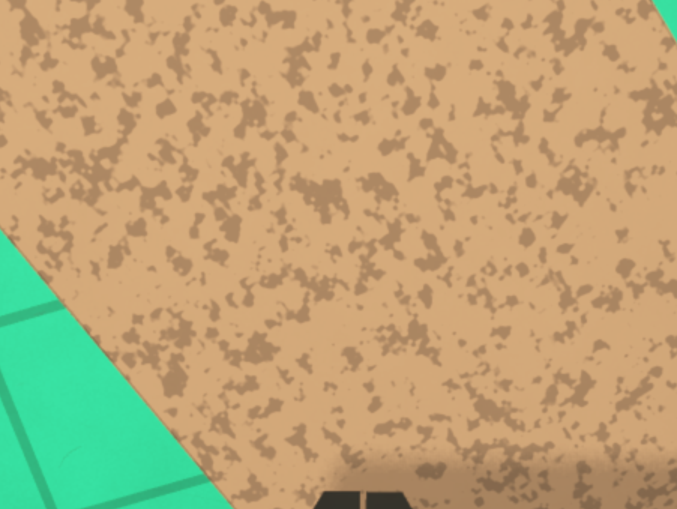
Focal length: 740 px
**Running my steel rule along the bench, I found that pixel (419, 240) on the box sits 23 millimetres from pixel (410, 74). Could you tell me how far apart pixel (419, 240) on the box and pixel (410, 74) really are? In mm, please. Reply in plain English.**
It's 23 millimetres, as stated.

